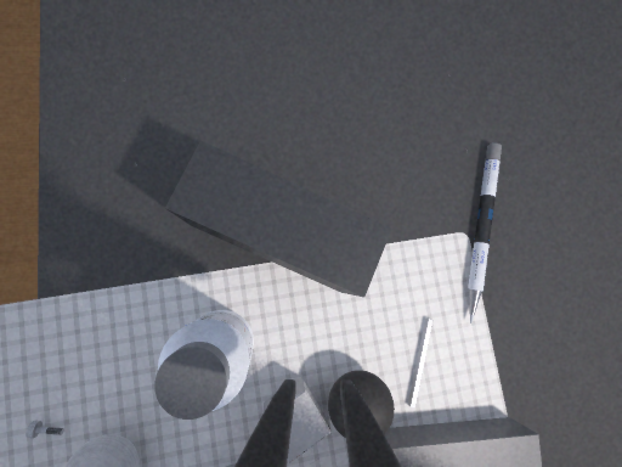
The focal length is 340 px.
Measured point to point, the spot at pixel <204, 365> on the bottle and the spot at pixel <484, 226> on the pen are 0.221 m apart.
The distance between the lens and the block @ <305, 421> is 0.211 m.
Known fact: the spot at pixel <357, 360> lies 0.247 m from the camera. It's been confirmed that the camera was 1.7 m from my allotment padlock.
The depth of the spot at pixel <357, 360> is 0.247 m.
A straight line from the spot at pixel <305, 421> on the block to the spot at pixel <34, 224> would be 0.882 m long.
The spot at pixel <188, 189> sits 0.186 m from the camera.
